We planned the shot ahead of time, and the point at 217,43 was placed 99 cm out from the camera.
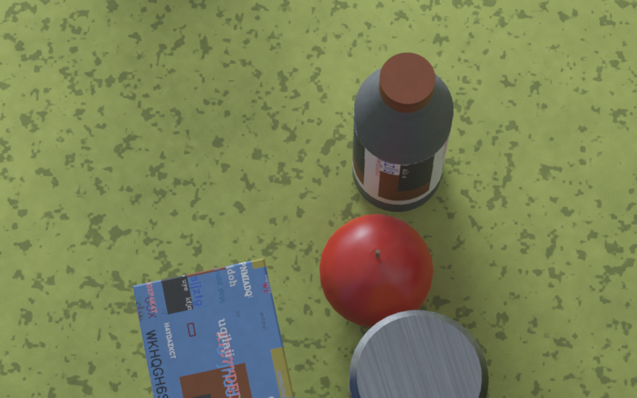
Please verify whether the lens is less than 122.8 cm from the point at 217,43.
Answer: yes
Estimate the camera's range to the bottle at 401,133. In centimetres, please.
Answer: It's 84.4 cm away.
